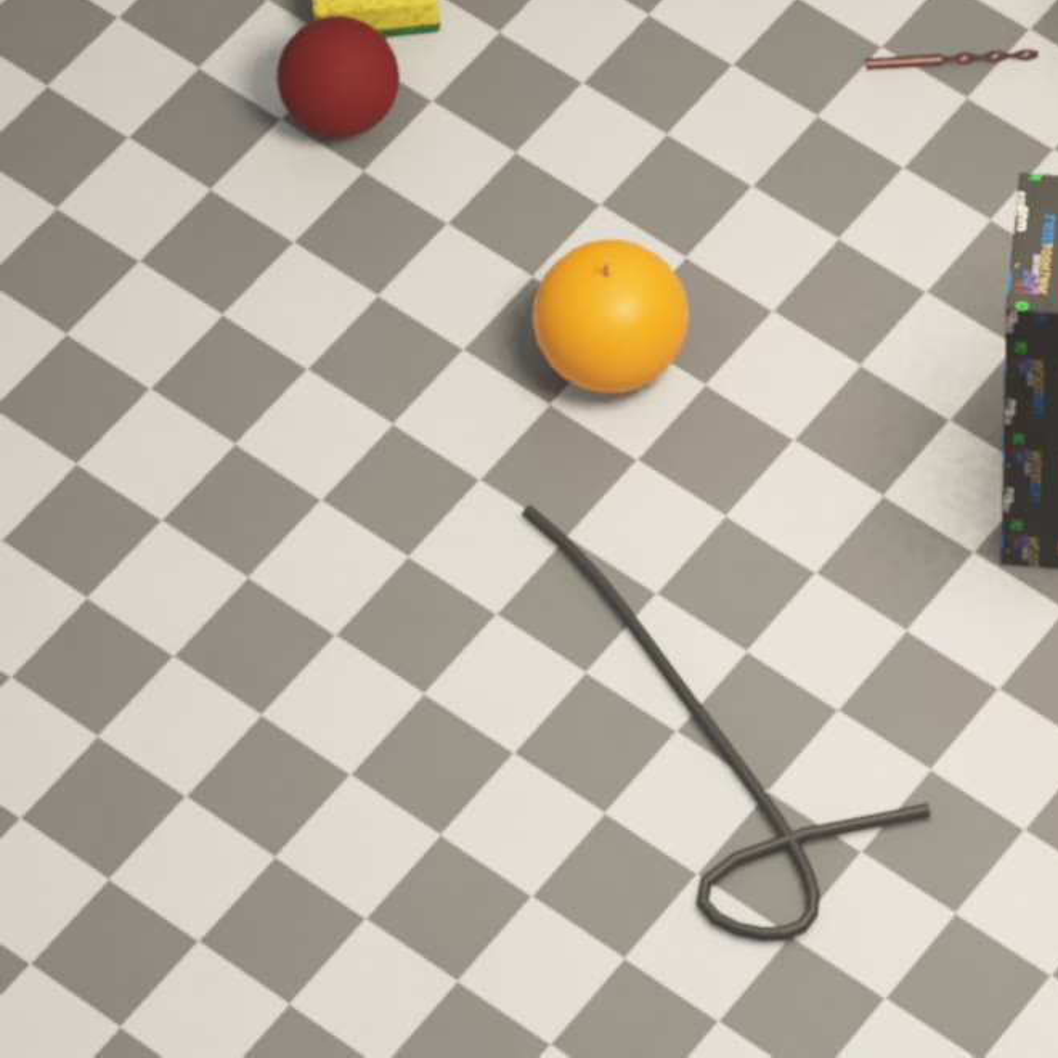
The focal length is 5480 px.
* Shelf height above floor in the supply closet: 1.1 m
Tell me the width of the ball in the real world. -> 0.06 m
